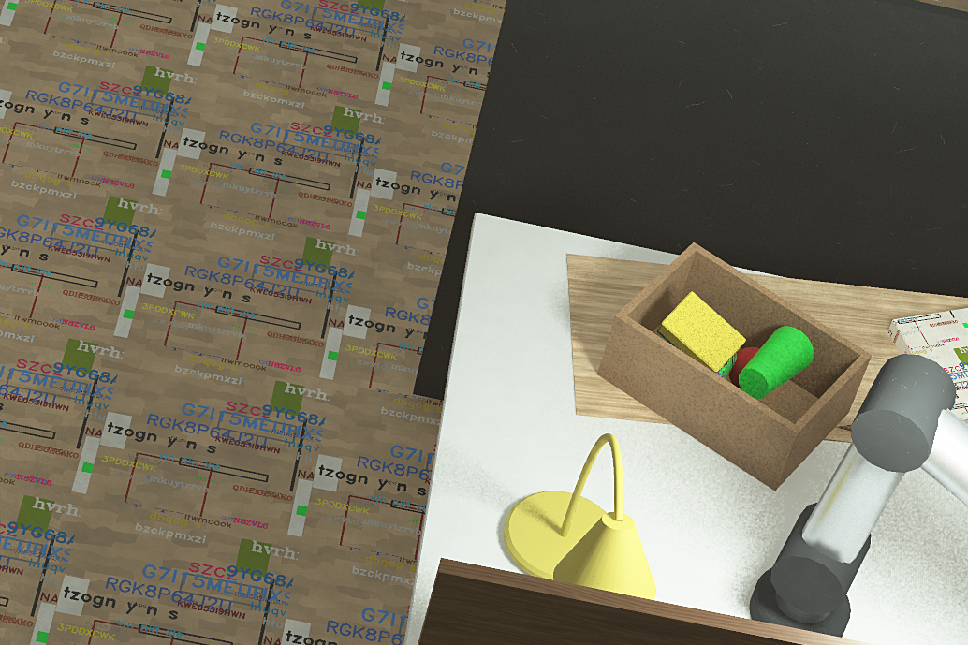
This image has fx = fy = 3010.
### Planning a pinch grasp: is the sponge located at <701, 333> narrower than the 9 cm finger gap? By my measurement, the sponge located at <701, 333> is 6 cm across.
yes

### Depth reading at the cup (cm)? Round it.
That's 344 cm.

